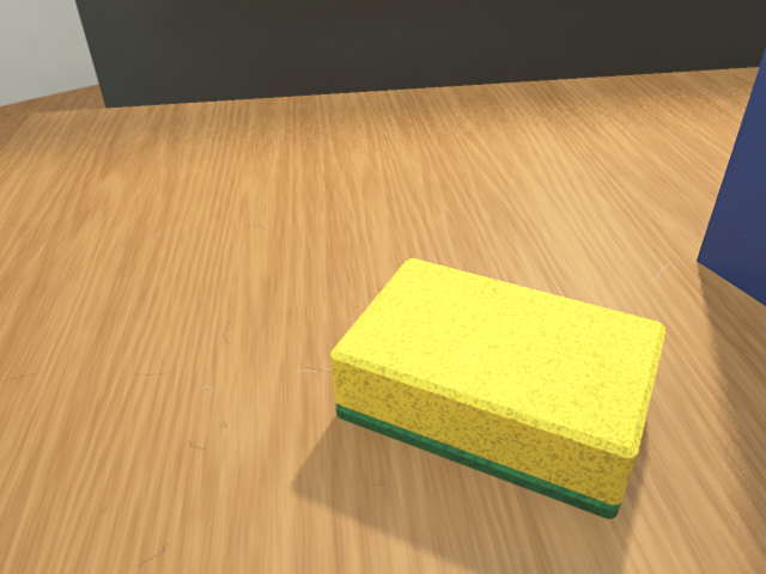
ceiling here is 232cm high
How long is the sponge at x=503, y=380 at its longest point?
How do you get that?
Distance ~ 19.6 cm
Endpoints: (352, 327), (644, 424)
Size in the image = sqrt((644 - 352)**2 + (424 - 327)**2) = 308 px
Focal length ~ 650 px
Real size = distance * size in the image / focal length = 19.6 * 308 / 650 = 9.3 cm
